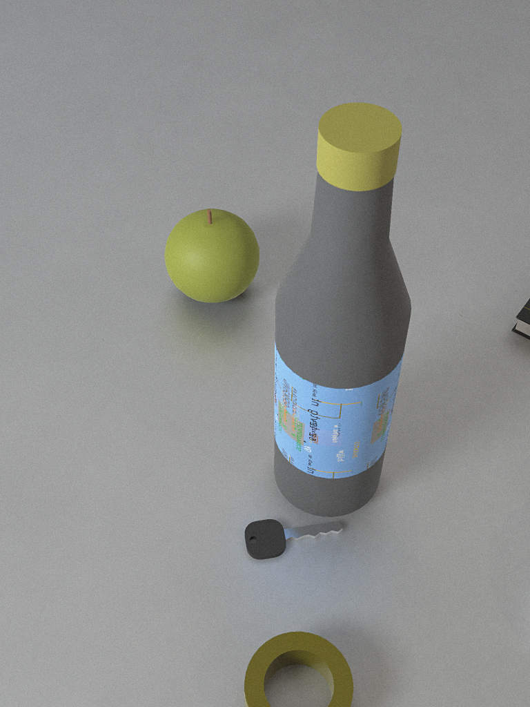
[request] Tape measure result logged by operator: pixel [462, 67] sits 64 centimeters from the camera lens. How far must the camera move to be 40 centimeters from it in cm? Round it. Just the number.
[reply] 24
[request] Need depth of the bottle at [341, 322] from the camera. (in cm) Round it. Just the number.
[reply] 31
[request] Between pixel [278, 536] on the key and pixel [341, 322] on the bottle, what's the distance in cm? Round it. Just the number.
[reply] 13
